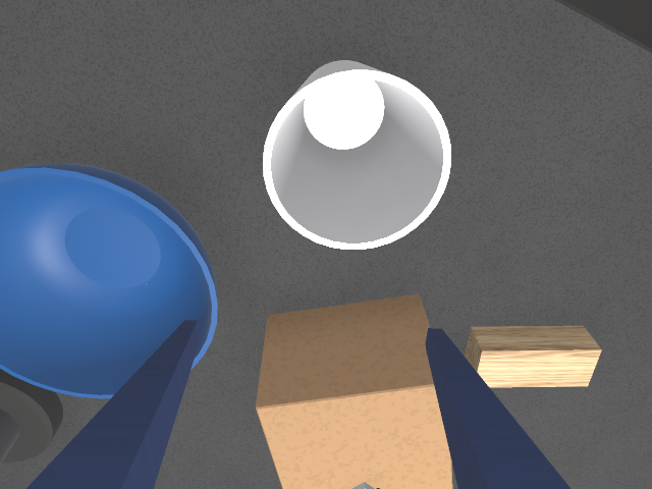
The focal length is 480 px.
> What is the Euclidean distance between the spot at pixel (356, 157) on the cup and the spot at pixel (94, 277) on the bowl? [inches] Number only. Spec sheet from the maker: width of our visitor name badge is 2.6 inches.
7.1
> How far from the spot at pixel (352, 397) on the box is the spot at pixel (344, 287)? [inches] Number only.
3.2
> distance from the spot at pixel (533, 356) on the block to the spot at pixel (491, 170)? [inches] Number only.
5.1
